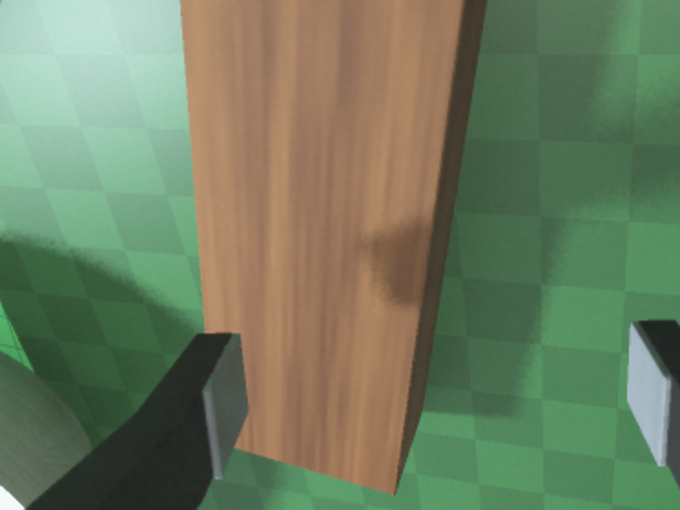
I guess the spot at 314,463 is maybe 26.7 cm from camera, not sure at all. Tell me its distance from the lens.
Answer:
21.7 cm
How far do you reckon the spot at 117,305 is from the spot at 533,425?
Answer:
13.9 cm
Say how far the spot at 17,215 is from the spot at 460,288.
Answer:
14.2 cm
